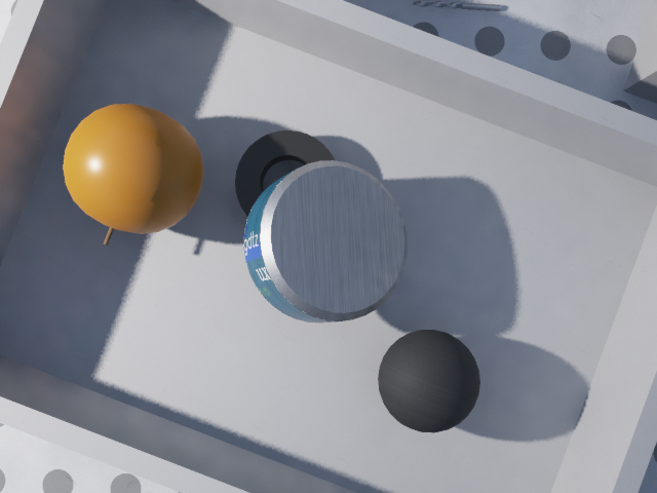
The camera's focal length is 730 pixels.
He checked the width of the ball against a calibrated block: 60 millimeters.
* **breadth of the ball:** 60 millimeters.
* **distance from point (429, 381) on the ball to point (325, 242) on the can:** 99 millimeters.
